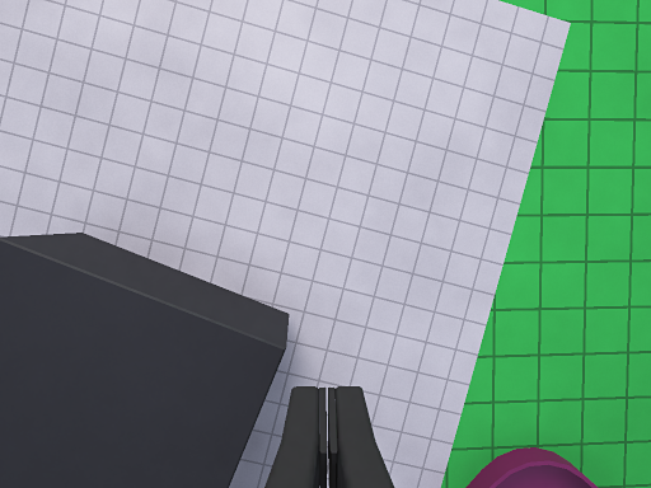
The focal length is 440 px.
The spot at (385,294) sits 24.7 cm from the camera.
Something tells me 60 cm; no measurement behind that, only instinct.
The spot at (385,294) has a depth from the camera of 24.7 cm.
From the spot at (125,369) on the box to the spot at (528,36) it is 26.1 cm.
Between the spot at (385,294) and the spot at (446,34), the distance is 14.6 cm.
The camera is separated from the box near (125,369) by 17.3 cm.
